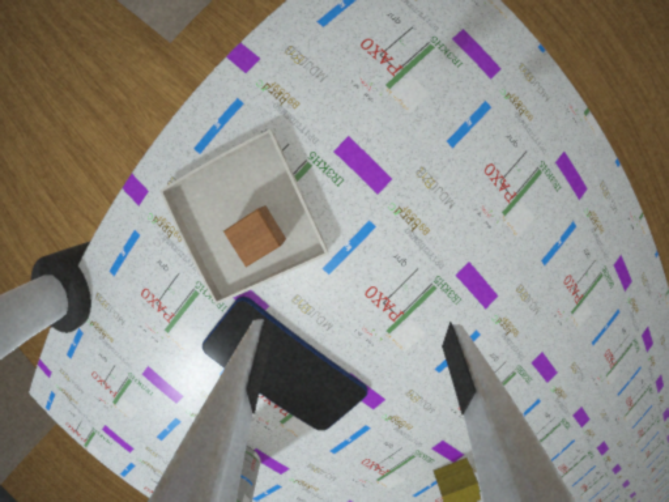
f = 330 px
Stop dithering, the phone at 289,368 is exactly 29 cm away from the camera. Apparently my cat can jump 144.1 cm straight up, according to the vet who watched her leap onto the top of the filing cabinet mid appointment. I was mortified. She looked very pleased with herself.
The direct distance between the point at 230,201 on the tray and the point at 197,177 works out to 3.7 cm.
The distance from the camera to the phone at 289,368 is 29 cm.
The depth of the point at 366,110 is 25.2 cm.
